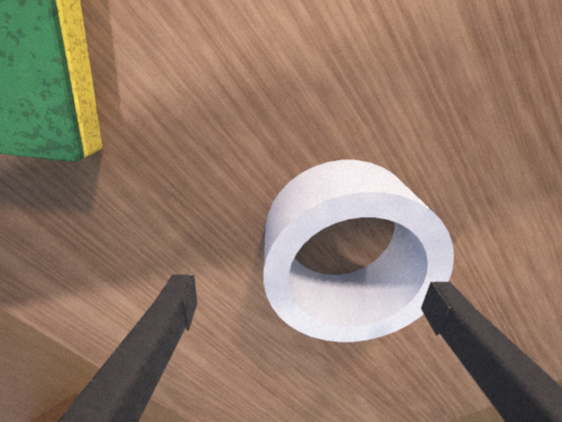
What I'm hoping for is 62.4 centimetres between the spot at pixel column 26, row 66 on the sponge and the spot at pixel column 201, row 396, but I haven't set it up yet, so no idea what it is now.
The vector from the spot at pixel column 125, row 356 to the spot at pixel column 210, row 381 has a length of 22.1 centimetres.
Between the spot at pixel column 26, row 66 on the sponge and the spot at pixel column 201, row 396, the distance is 29.4 centimetres.
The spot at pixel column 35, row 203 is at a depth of 18.8 centimetres.
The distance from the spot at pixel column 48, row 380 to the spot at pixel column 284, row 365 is 208.7 centimetres.
